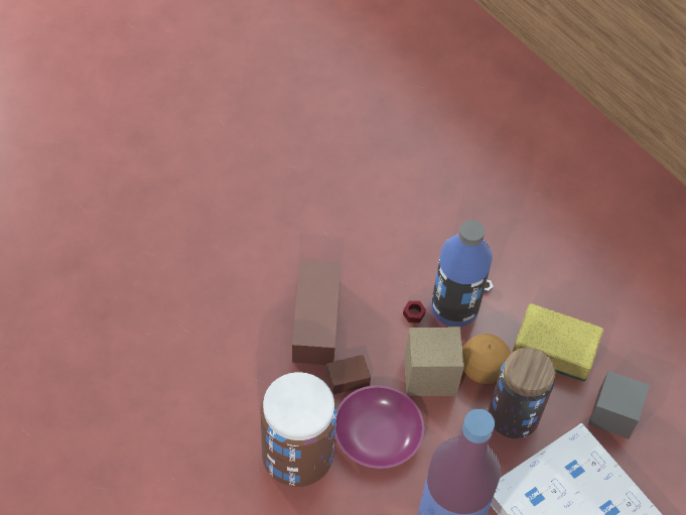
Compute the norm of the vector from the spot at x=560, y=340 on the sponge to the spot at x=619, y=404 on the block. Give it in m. 0.1 metres
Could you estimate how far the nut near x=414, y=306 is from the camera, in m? 1.7 metres
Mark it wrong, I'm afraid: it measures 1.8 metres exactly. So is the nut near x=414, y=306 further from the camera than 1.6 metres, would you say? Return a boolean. True
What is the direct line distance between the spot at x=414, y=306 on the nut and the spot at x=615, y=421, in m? 0.3 metres
